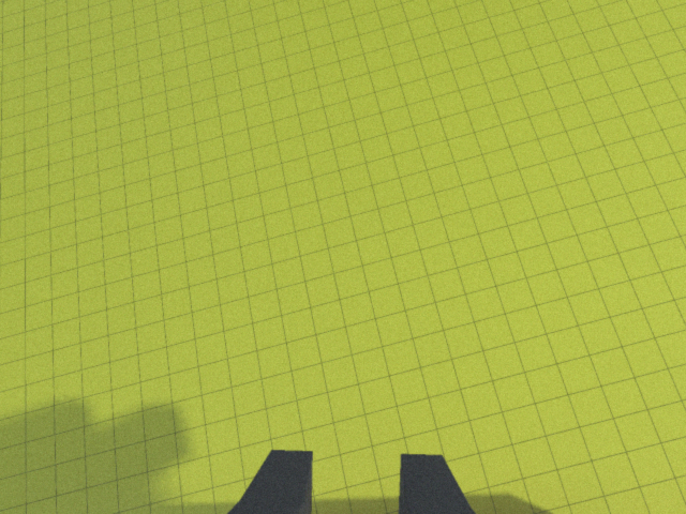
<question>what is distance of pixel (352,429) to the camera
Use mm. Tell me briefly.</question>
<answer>Somewhere near 194 mm.</answer>
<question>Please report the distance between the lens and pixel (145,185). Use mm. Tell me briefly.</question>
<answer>Close to 241 mm.</answer>
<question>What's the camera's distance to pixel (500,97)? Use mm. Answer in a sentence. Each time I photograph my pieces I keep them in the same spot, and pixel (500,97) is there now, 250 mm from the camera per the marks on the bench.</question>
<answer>The depth is 250 mm.</answer>
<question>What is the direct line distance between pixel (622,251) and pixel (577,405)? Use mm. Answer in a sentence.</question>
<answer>It comes to 46 mm.</answer>
